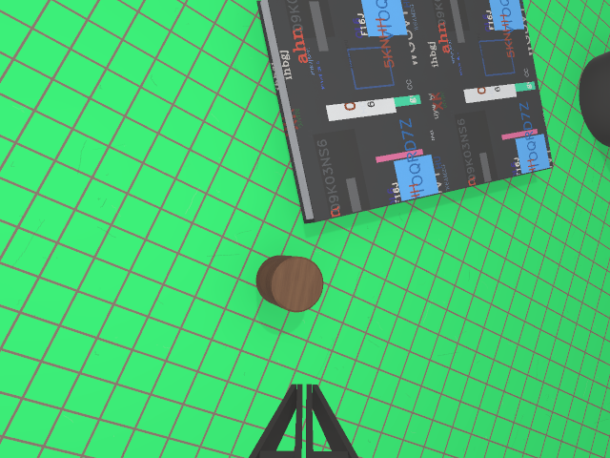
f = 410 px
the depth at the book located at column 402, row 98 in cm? The depth is 29 centimeters.
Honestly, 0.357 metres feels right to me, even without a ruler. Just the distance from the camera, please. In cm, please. 29 centimeters, roughly.
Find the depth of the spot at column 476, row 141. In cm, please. It's about 31.3 centimeters away.
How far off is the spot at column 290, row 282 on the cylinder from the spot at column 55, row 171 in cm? It's about 14.3 centimeters.
